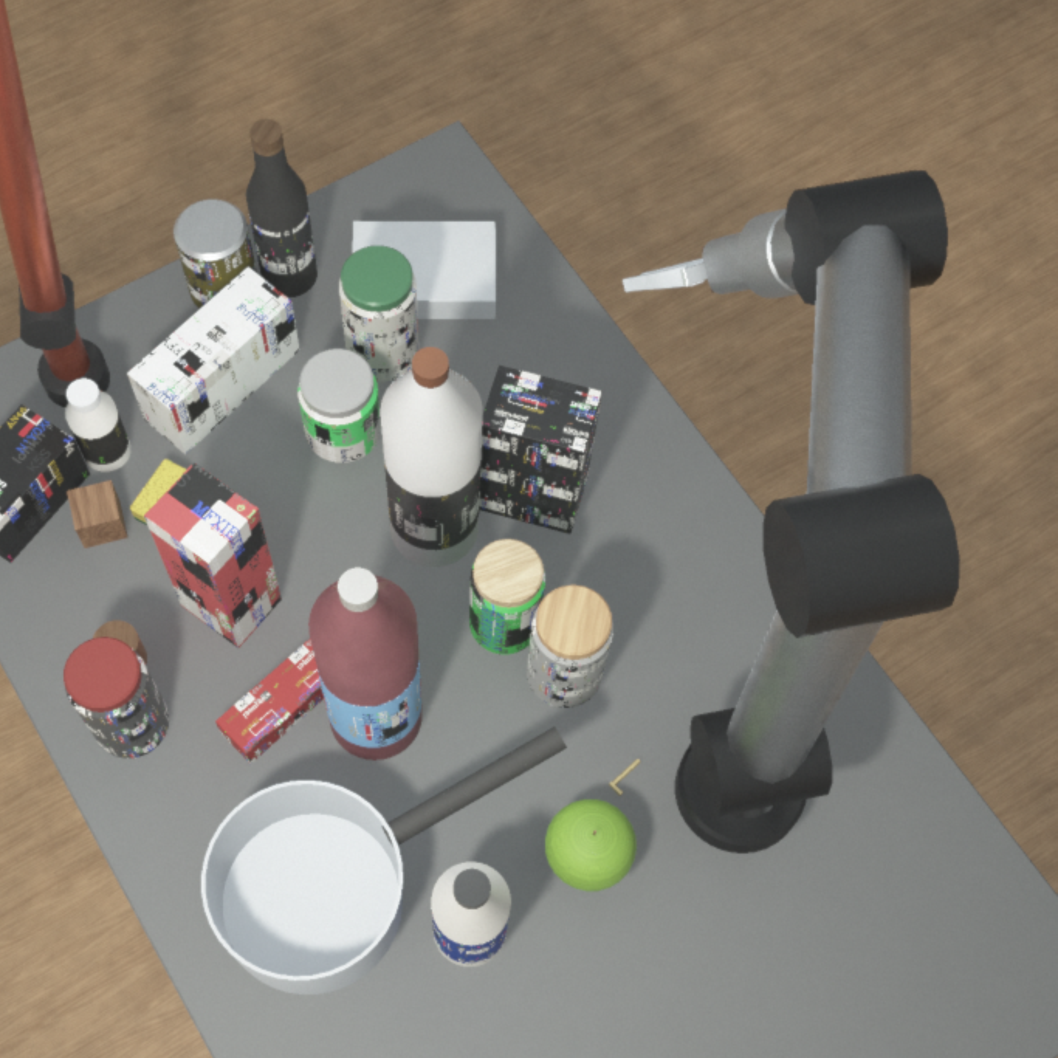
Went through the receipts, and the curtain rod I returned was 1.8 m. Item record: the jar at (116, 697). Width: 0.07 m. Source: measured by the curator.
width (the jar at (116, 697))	0.07 m
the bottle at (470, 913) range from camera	1.29 m
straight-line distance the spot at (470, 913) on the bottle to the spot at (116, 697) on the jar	0.36 m
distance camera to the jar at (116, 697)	1.37 m
